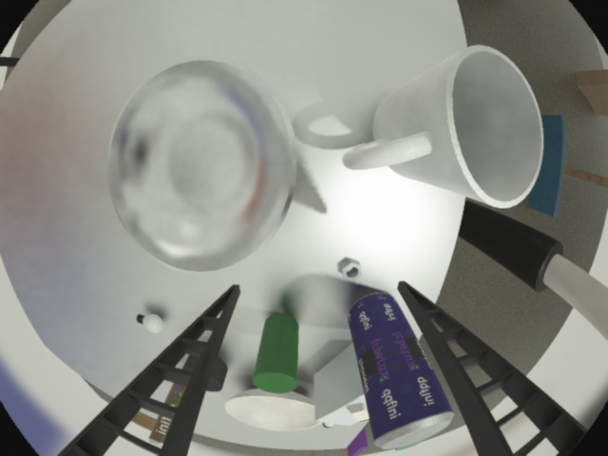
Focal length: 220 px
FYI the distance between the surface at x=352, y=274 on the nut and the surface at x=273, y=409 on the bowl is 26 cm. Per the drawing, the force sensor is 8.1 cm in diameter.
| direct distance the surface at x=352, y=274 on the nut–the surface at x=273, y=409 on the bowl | 26 cm |
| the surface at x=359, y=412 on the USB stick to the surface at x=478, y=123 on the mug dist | 23 cm |
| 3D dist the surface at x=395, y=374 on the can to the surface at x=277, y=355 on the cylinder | 8 cm |
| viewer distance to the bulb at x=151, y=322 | 16.9 cm |
